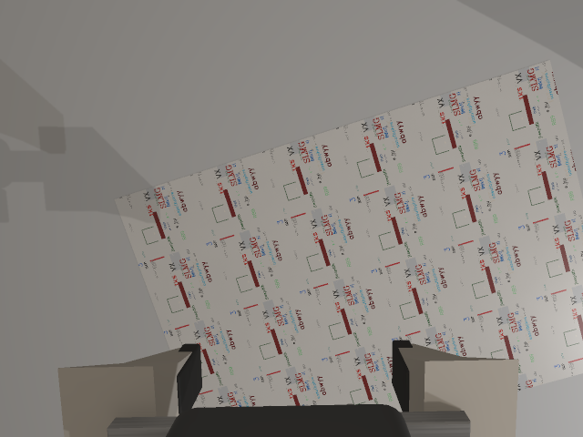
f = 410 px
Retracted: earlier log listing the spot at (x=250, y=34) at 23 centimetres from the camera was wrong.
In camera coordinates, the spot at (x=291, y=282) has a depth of 28 centimetres.
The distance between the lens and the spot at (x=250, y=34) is 26.2 centimetres.
